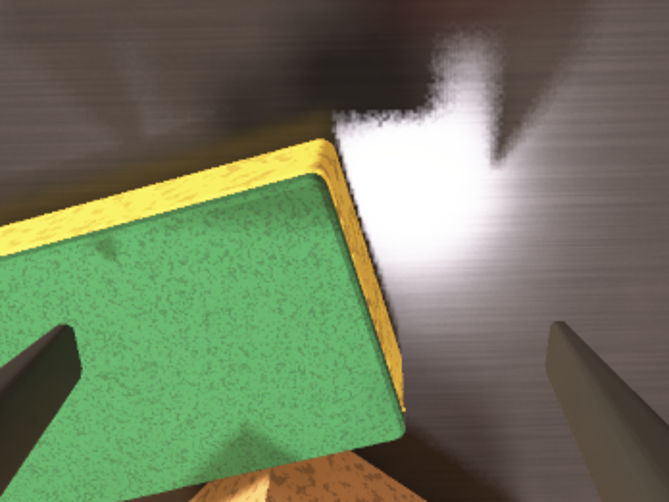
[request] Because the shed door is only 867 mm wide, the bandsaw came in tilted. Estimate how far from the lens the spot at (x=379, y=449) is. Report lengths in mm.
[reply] 200 mm
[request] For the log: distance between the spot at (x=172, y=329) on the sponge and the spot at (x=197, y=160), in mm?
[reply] 43 mm
